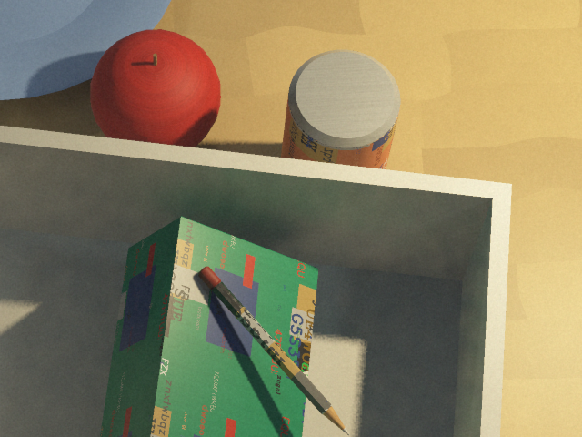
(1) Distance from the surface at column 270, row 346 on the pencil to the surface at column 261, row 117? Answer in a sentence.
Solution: Measured point to point, the surface at column 270, row 346 on the pencil and the surface at column 261, row 117 are 218mm apart.
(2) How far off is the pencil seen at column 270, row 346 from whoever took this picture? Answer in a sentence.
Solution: The pencil seen at column 270, row 346 is at a depth of 994mm.
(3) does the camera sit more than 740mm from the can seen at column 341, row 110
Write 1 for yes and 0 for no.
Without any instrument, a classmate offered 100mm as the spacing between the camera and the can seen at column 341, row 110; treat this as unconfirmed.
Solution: 1.
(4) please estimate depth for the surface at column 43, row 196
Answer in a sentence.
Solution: The surface at column 43, row 196 sits 1067mm from the camera.
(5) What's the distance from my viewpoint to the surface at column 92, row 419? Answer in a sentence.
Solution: Seen from the camera, the surface at column 92, row 419 lies at a depth of 1063mm.
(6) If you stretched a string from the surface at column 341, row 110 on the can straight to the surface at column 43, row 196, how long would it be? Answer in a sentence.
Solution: The surface at column 341, row 110 on the can and the surface at column 43, row 196 are 189mm apart.
